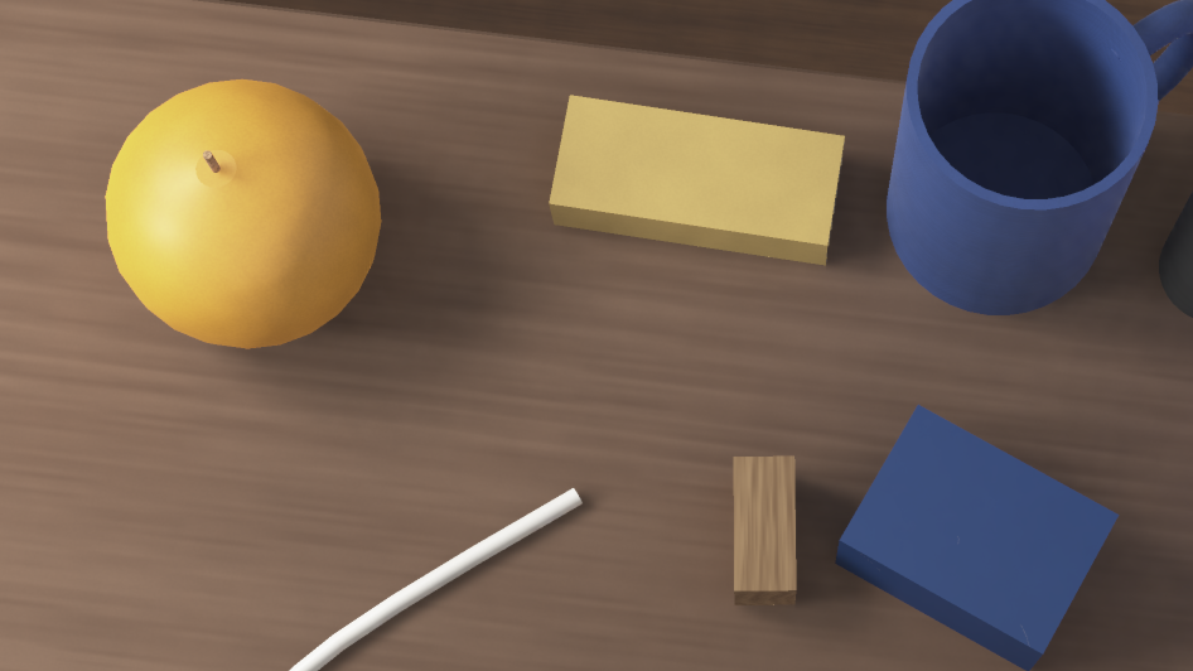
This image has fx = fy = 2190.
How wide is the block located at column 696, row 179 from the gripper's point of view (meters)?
0.04 m.
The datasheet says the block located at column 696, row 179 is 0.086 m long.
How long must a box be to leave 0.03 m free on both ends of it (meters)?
0.146 m.
